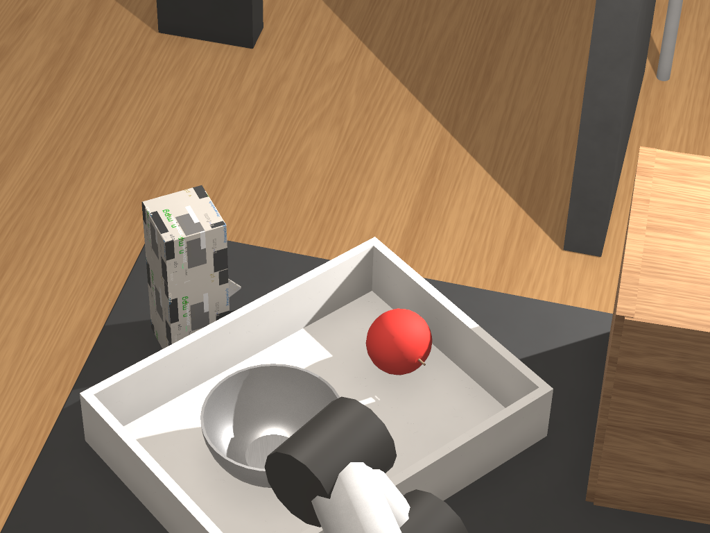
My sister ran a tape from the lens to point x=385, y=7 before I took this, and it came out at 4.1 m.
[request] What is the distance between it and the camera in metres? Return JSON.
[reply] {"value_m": 4.1}
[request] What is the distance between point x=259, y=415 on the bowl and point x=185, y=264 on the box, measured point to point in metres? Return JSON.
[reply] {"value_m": 0.19}
